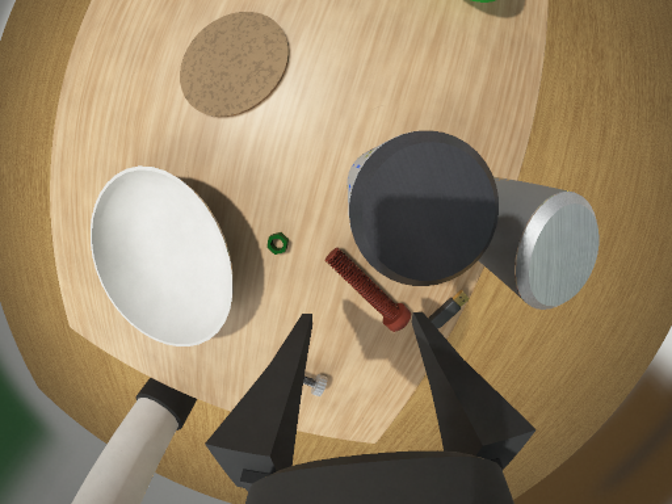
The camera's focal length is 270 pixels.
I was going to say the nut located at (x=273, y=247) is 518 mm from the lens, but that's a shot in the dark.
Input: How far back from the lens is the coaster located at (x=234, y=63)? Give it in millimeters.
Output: 172 mm
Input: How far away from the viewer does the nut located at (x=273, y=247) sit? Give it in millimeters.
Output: 222 mm
